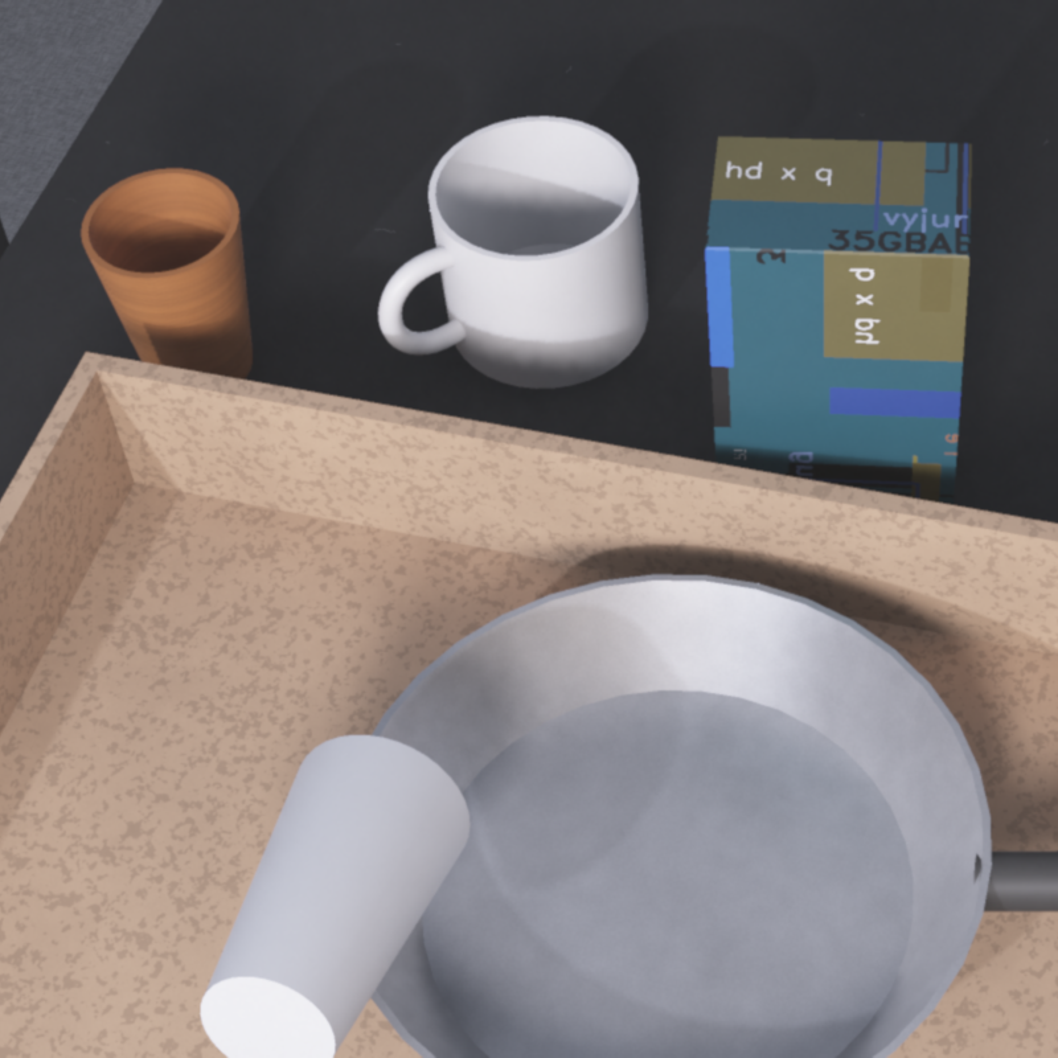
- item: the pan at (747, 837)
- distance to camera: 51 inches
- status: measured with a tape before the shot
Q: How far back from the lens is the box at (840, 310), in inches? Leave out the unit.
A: 50
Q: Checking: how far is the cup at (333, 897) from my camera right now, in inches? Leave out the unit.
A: 43.5
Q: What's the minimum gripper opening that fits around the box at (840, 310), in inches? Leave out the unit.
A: 5.2
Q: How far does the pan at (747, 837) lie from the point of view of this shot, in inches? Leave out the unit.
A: 51
